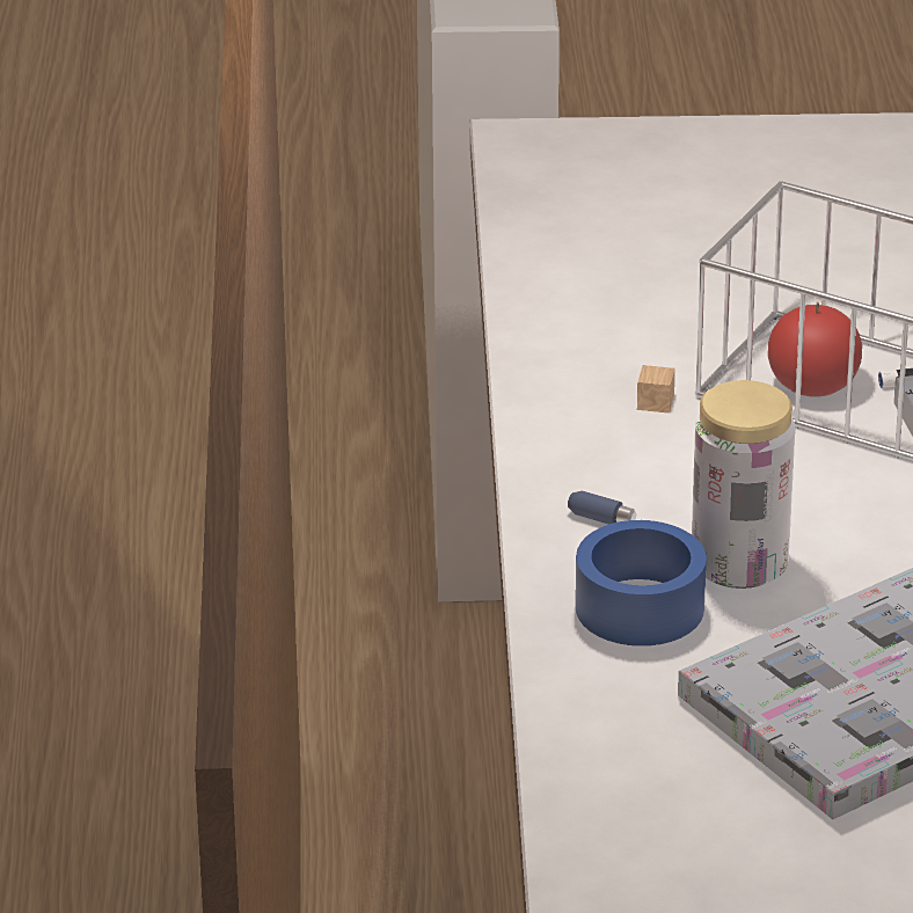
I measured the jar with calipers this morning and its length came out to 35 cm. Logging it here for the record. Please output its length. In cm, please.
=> 35 cm.
